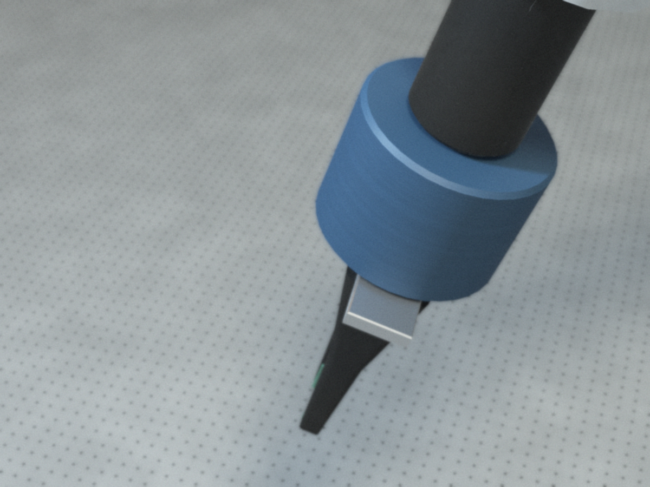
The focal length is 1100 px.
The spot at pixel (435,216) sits 35.2 centimetres from the camera.
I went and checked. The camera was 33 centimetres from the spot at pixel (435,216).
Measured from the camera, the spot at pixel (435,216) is 33 centimetres away.
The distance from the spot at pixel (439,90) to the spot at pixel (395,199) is 3.5 centimetres.
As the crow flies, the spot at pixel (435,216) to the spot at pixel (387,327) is 4 centimetres.
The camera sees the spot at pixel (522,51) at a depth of 30.5 centimetres.
